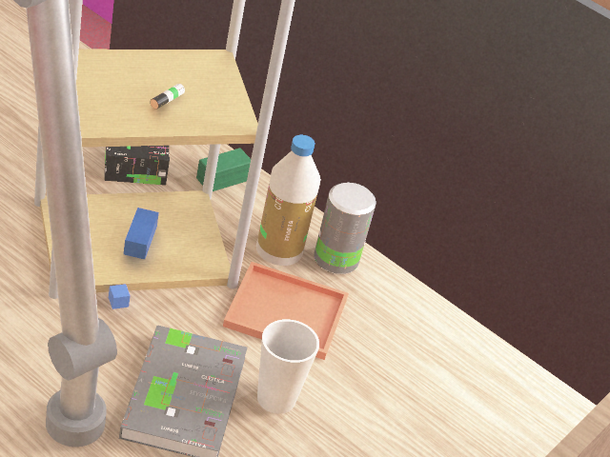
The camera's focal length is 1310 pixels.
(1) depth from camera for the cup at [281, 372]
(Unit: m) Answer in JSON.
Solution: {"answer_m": 1.58}
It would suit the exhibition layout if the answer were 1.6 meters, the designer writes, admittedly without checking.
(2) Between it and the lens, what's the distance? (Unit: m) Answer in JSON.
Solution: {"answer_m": 1.58}
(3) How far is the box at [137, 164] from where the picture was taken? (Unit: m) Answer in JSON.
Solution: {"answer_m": 1.9}
